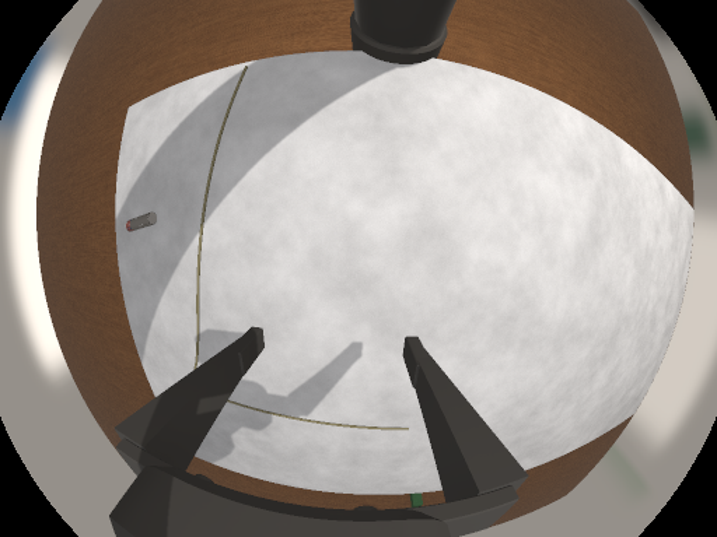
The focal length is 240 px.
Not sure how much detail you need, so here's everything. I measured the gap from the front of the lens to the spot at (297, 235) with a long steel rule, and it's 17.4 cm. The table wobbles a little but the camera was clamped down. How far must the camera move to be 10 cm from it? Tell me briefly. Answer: That comes to 7.4 cm.
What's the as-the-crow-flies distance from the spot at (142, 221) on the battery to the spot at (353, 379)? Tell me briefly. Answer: Straight line: 25.1 cm.
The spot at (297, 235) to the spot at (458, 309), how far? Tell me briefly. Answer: 13.9 cm
